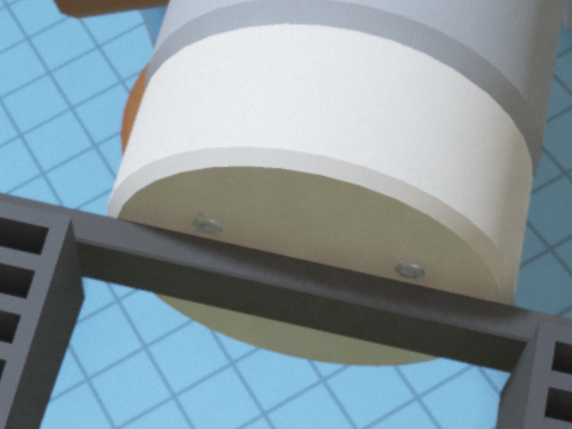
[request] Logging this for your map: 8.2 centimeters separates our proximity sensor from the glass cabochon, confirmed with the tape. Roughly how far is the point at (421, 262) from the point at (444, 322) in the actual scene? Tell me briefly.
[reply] approx 1.2 centimeters
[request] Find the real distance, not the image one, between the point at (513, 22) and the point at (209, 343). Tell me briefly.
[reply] Around 30.9 centimeters.
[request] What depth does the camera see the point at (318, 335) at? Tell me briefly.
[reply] 23.9 centimeters or so.
